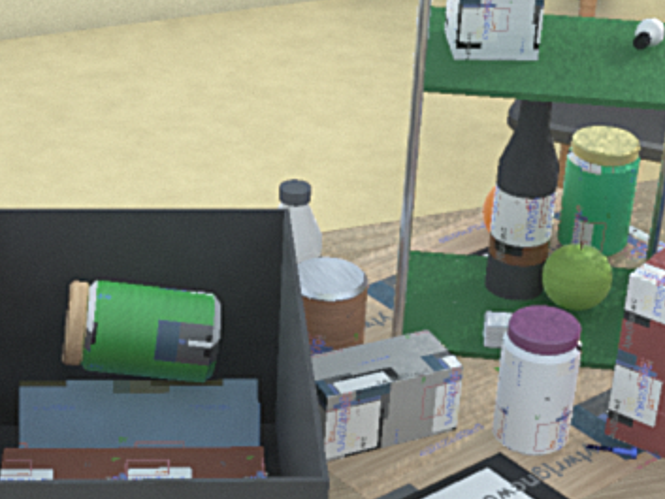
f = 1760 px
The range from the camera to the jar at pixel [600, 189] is 1.84 meters.
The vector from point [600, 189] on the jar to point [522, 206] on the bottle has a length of 0.14 meters.
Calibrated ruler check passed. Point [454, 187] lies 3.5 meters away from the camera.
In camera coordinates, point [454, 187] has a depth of 3.5 meters.
